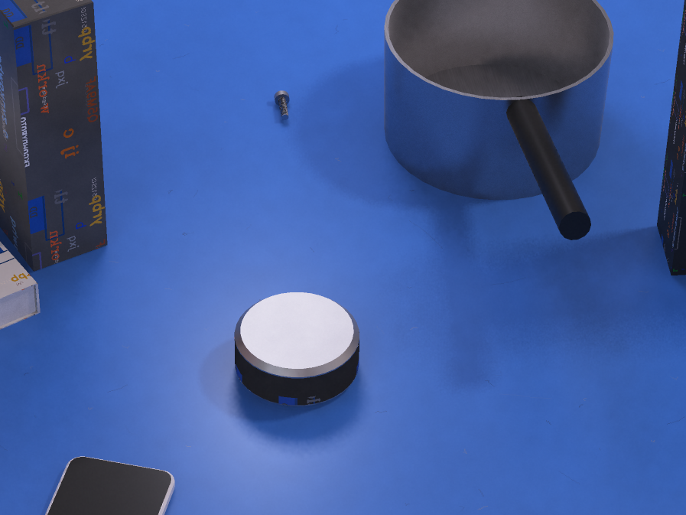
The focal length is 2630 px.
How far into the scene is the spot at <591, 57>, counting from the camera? about 2 m
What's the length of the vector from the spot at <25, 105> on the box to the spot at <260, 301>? about 0.21 m
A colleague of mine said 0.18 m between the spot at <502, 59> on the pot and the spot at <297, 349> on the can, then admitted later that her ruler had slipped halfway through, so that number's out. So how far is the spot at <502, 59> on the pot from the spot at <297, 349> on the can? about 0.4 m
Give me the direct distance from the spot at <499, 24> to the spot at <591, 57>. about 0.08 m
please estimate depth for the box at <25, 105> about 1.78 m
